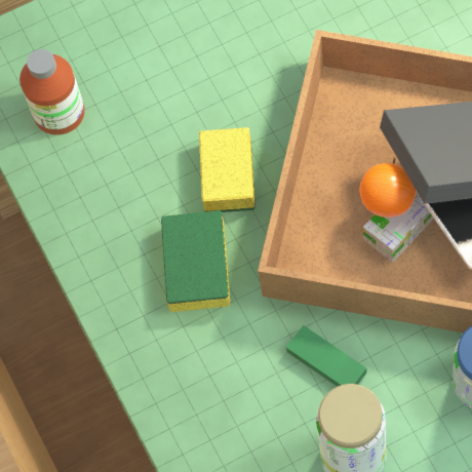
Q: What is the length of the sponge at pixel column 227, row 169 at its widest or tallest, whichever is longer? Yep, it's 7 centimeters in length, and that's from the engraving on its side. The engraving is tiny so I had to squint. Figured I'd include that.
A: 7 centimeters.
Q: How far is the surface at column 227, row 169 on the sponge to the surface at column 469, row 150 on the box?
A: 21 centimeters.
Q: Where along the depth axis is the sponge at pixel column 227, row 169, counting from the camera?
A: 164 centimeters.
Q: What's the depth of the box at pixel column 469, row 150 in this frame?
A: 159 centimeters.
